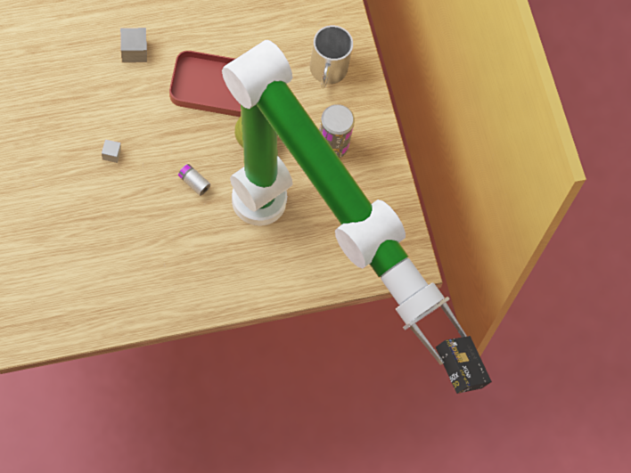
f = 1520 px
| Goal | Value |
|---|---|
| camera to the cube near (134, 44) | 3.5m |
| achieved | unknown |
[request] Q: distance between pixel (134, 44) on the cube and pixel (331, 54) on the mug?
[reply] 0.41m
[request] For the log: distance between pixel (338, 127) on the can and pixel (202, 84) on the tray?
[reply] 0.33m
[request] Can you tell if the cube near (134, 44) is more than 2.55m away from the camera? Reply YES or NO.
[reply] YES
